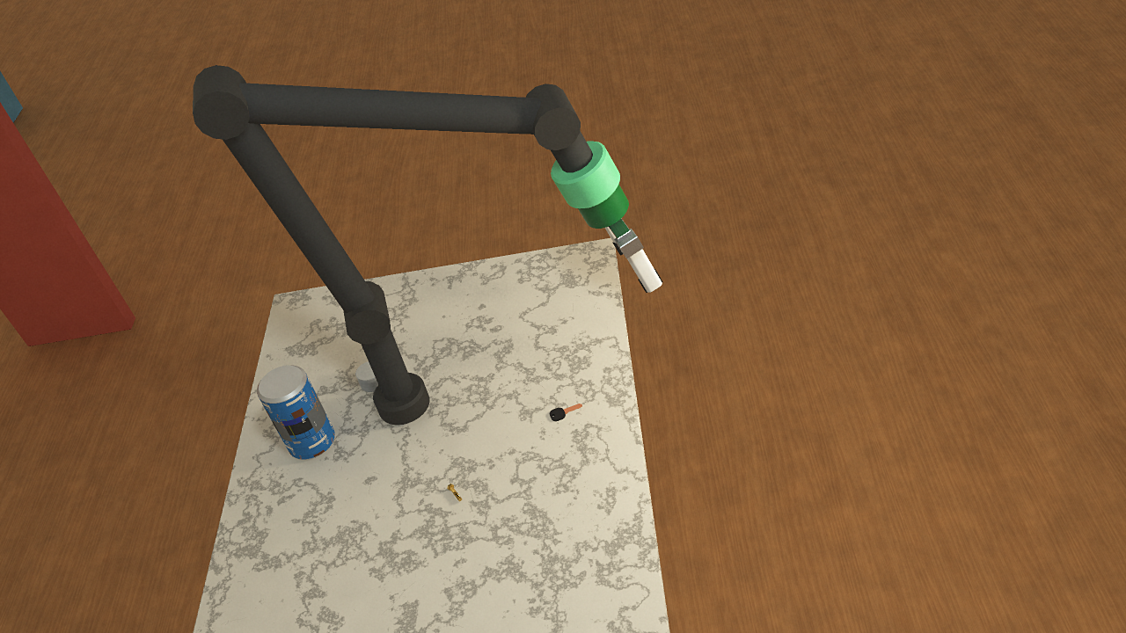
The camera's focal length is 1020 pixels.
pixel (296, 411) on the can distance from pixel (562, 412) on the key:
0.34 m.
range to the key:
1.35 m.
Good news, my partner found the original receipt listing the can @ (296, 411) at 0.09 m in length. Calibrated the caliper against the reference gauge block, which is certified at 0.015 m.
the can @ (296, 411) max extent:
0.09 m.
